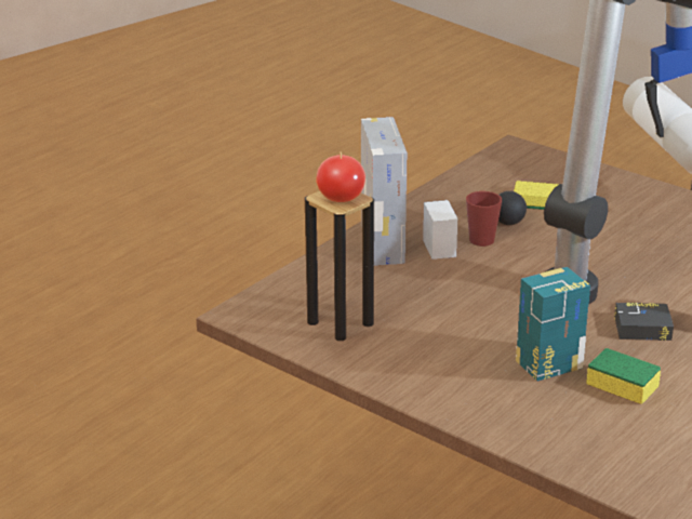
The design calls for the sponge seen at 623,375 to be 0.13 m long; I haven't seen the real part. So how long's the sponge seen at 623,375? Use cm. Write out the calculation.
Depth ≈ 220.0 cm
Edge pixels: (590, 363), (656, 387)
Apparent span = √((656 - 590)² + (387 - 363)²) = 70 px
Focal length ≈ 1400 px
True span = depth × apparent span / focal length = 220.0 × 70 / 1400 = 11.0 cm
